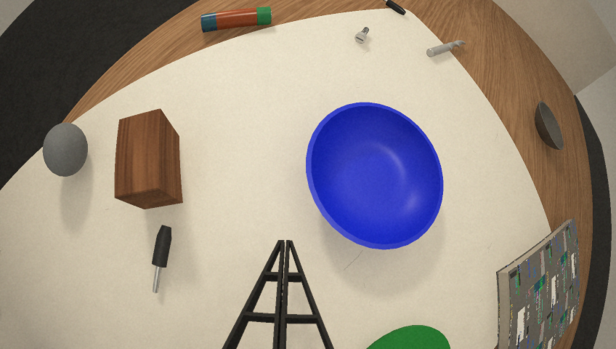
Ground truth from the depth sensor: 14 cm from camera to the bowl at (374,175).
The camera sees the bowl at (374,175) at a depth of 14 cm.
